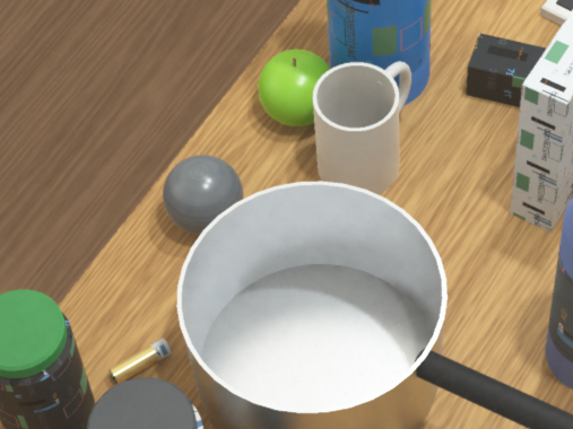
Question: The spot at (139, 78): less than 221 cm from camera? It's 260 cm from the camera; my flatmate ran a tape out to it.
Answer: no

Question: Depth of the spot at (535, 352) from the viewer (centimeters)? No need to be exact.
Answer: 137 cm

